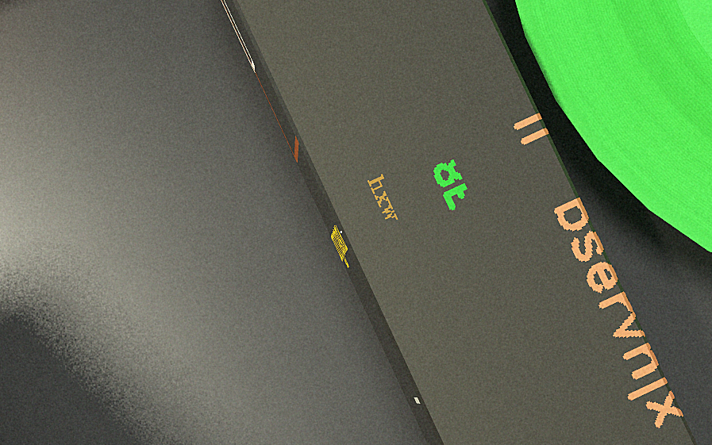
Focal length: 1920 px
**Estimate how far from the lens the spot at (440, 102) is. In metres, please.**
0.383m

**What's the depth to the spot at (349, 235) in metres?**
0.38m

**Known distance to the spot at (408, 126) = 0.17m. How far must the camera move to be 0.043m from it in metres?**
0.127m

